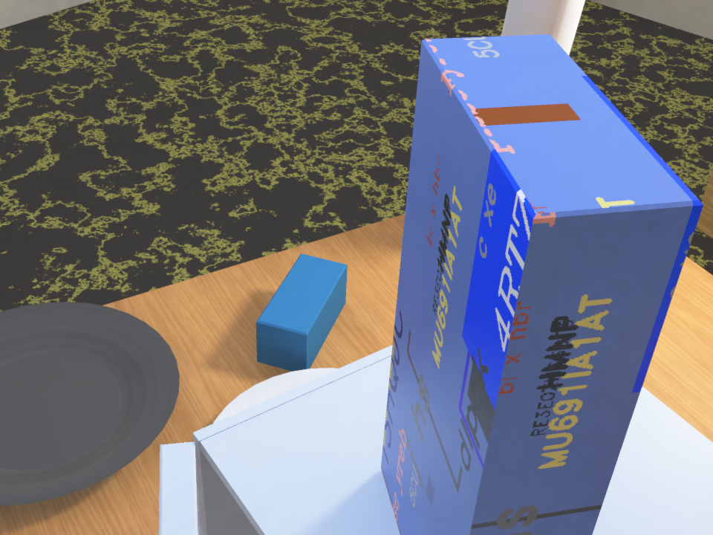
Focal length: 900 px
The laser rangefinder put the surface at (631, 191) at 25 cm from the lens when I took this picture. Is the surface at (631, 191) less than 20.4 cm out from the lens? No
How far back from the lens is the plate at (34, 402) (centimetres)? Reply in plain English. The camera is 94 cm from the plate at (34, 402).
